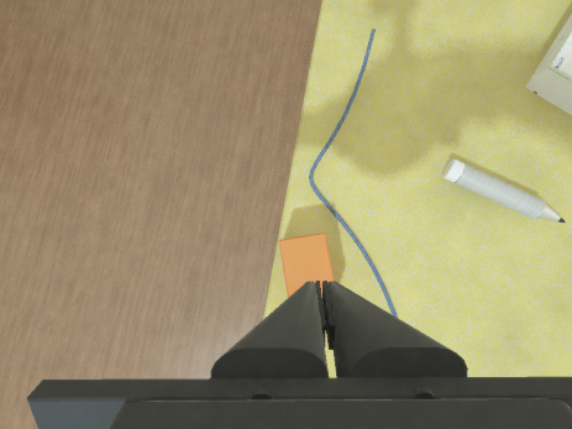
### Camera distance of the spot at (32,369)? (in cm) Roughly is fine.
113 centimetres.

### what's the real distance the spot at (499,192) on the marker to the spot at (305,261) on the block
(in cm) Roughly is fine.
17 centimetres.

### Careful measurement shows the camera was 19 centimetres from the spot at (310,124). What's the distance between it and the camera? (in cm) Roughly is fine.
19 centimetres.

